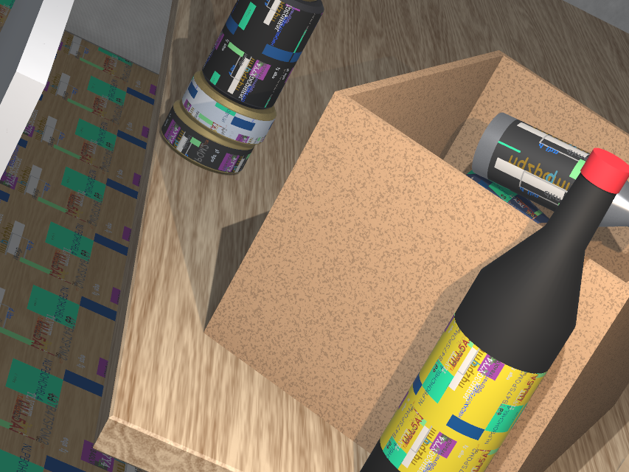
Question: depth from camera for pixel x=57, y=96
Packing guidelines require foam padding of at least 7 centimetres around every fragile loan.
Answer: About 420 centimetres.

